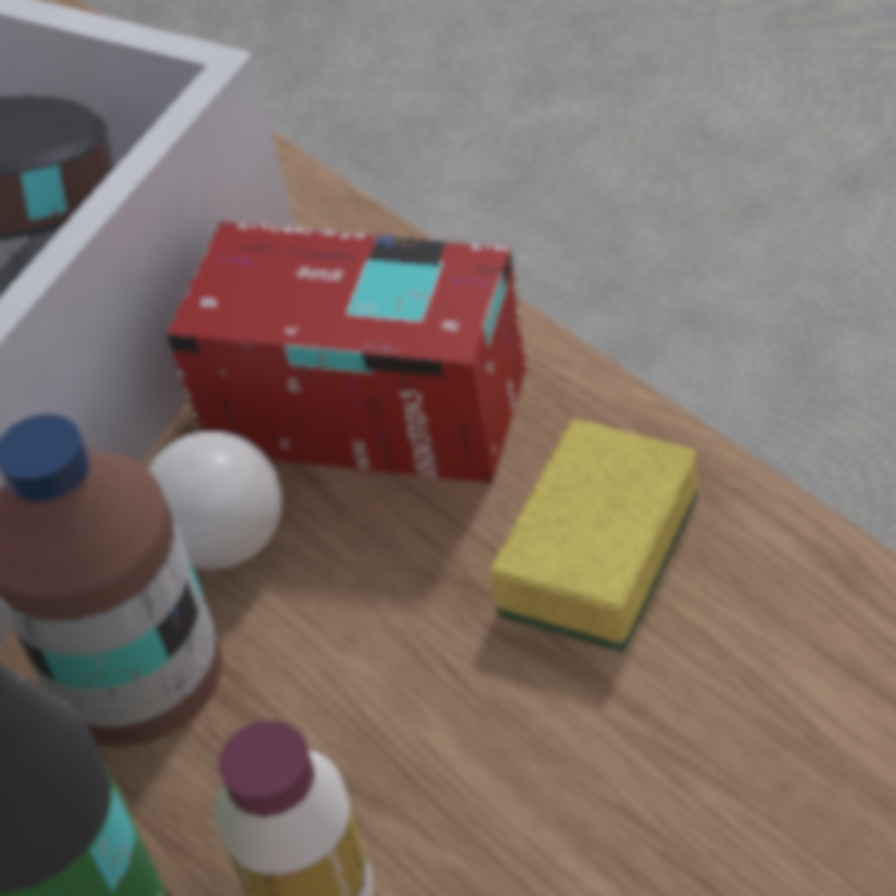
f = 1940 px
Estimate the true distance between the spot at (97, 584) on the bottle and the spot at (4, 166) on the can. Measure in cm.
20.5 centimetres
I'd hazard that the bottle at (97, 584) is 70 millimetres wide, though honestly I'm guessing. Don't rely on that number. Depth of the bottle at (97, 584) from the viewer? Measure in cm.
69 centimetres
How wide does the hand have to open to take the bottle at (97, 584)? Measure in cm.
6.5 centimetres
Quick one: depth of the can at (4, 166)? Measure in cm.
79.2 centimetres
